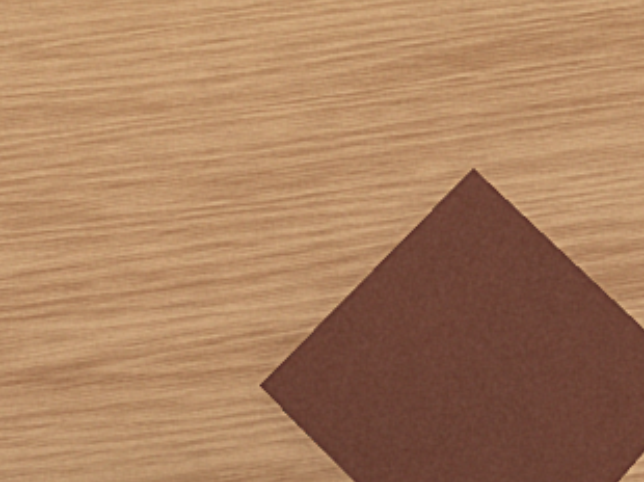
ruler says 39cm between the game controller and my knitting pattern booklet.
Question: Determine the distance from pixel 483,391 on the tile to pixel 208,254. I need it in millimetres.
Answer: approximately 103 mm

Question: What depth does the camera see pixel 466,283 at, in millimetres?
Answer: approximately 315 mm

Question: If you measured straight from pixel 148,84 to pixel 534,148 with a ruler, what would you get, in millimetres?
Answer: approximately 140 mm

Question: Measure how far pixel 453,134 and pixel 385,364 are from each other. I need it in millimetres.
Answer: approximately 86 mm

